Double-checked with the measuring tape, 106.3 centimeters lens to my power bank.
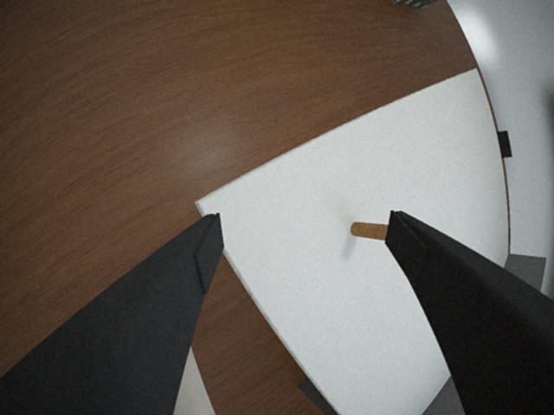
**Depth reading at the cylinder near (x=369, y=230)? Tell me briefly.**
Roughly 33.4 centimeters from the viewpoint.

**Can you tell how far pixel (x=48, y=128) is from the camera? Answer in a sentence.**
I'd say 58.3 centimeters.

